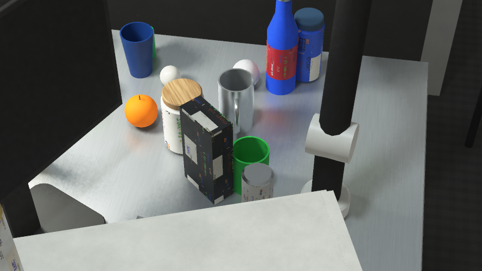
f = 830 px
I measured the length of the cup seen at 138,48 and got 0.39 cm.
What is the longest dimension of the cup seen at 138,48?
About 11 cm, going by the photo. Is 0.39 cm a typo?

